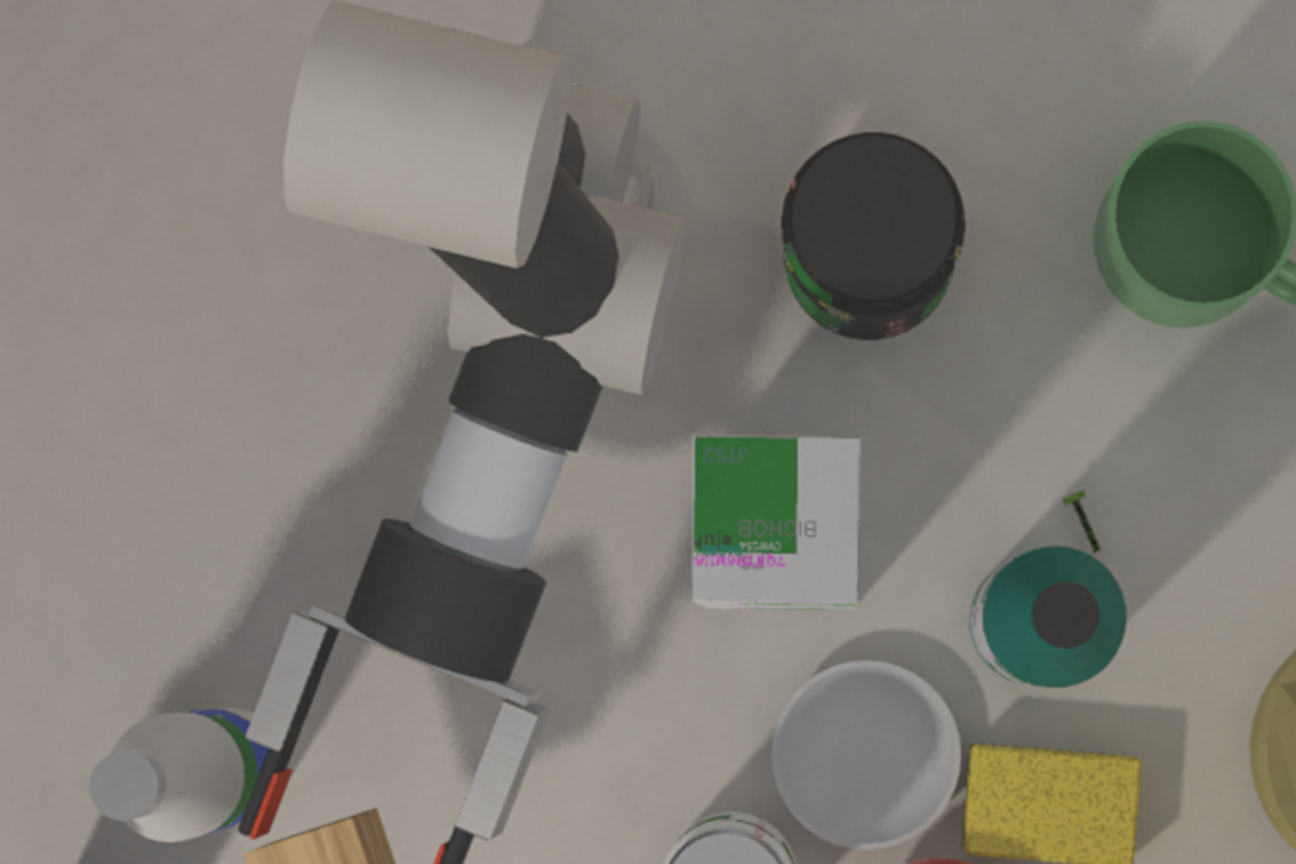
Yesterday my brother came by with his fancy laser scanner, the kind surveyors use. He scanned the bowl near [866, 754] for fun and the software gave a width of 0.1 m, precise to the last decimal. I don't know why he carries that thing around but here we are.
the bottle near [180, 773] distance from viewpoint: 1.4 m.
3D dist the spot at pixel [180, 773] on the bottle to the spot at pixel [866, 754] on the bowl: 0.4 m.
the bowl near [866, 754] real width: 0.1 m.
